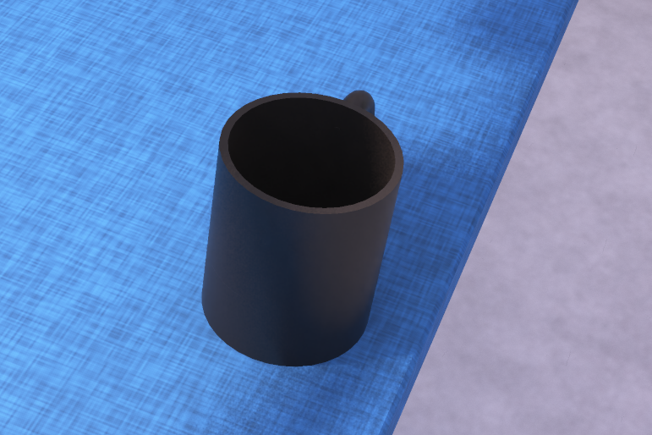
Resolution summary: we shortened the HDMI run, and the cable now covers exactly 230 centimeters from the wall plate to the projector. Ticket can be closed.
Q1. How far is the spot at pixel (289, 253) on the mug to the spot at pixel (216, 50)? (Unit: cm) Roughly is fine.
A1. around 20 centimeters

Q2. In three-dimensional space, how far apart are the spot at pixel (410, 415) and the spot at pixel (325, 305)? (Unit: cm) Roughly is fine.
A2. around 84 centimeters

